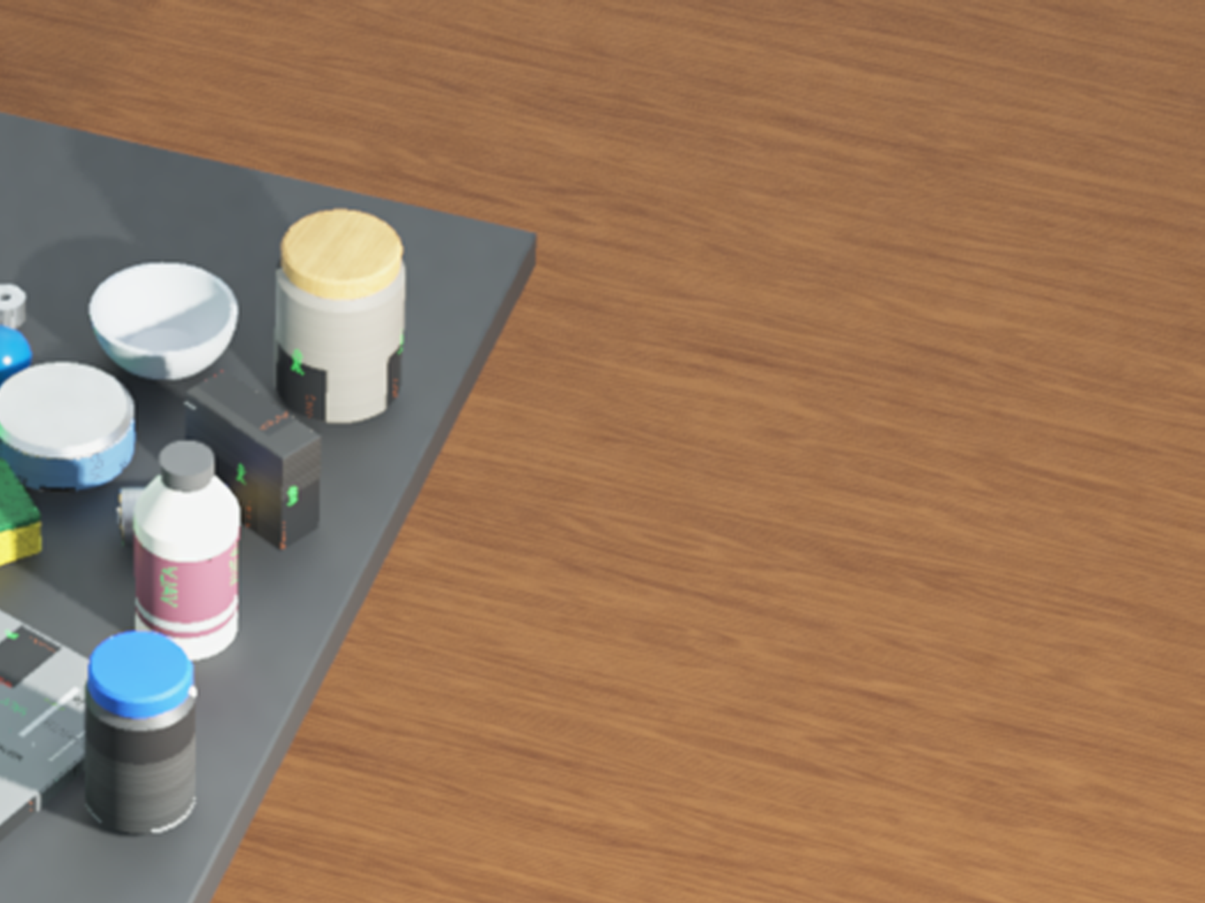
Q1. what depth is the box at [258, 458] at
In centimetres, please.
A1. 304 centimeters

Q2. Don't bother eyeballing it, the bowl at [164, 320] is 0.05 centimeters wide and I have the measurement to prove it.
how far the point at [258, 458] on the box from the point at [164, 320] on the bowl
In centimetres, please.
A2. 20 centimeters

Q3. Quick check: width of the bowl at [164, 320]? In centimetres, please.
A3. That 0.05 centimeters doesn't fit this picture. I'd estimate 8 centimeters.

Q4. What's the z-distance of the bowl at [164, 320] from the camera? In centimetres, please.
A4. 322 centimeters

